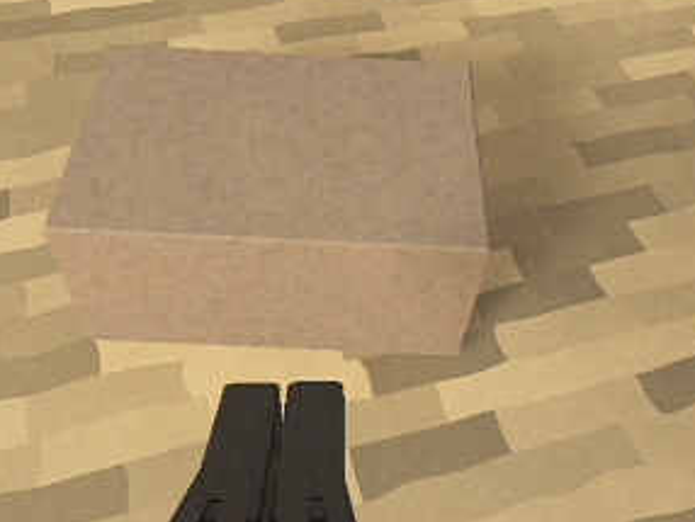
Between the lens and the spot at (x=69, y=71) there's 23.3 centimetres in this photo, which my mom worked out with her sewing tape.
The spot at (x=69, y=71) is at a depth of 23.3 centimetres.
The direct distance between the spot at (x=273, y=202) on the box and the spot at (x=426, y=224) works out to 3.1 centimetres.
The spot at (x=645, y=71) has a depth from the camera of 24.5 centimetres.
